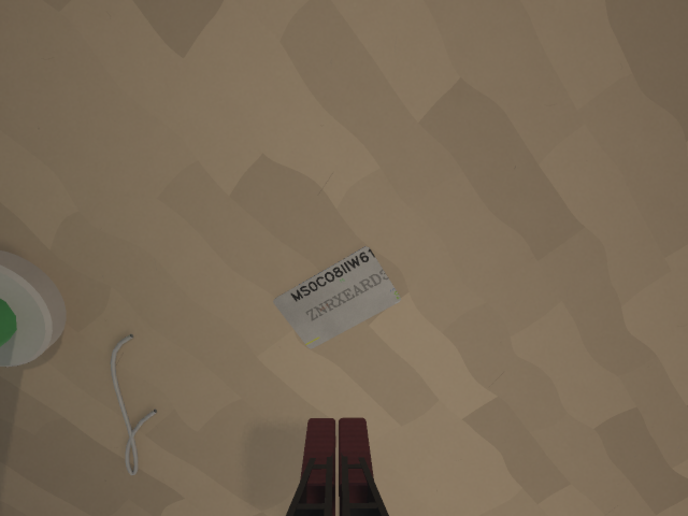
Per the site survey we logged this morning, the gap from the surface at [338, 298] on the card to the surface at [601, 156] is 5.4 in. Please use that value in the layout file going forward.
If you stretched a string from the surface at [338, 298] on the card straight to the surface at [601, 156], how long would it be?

5.4 in

